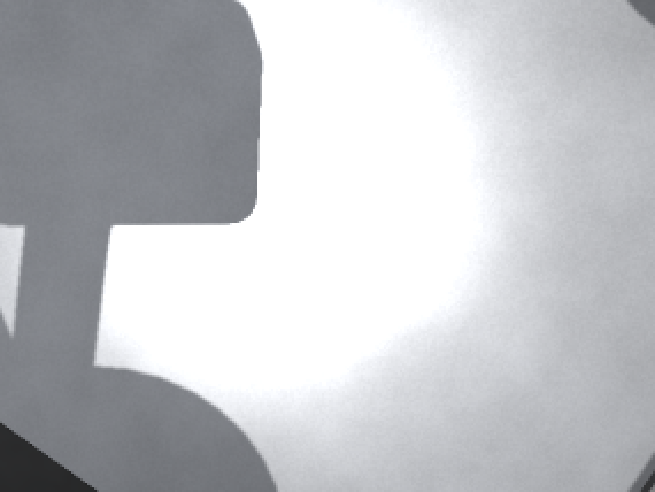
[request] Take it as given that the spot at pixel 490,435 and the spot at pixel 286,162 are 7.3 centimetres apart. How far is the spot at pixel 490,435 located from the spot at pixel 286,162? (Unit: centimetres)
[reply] 7.3
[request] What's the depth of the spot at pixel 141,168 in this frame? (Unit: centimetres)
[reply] 10.5
